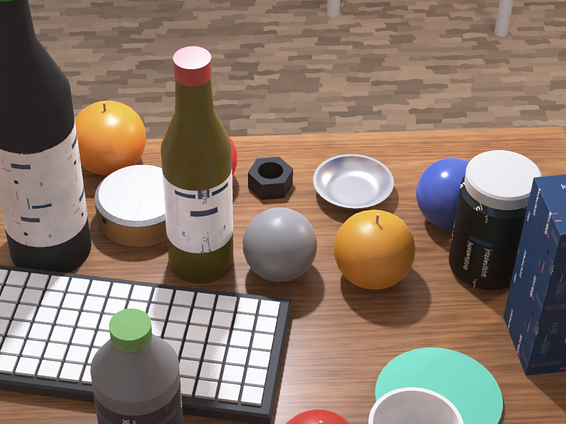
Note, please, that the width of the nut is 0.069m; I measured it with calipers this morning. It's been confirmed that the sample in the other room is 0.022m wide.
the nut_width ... 0.069m.
